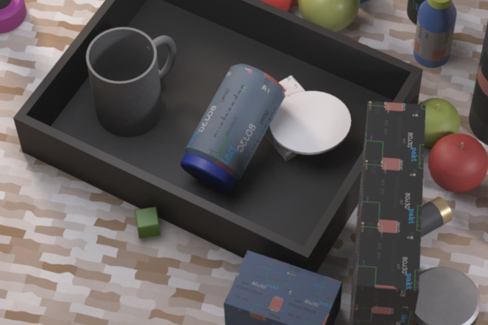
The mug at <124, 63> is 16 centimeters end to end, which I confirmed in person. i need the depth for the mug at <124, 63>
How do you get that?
Physical size = 16.0 cm (given)
Edges: (113, 134), (137, 29)
Apparent size = √((137 − 113)² + (134 − 29)²) = 108 px
Focal length ≈ 1430 px
Distance = focal length × physical size ÷ apparent size = 1430 × 16.0 ÷ 108 = 211.9 cm
